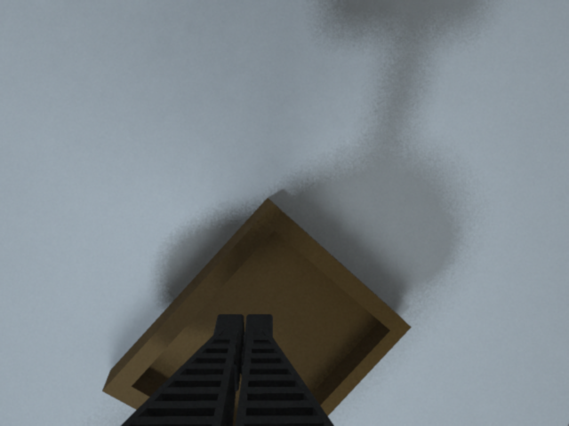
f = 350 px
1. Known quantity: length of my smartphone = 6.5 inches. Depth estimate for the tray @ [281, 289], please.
about 6.2 inches
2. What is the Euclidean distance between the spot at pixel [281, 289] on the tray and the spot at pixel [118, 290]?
about 2.7 inches
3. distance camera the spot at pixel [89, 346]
about 5.8 inches
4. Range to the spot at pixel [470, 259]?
about 7.1 inches
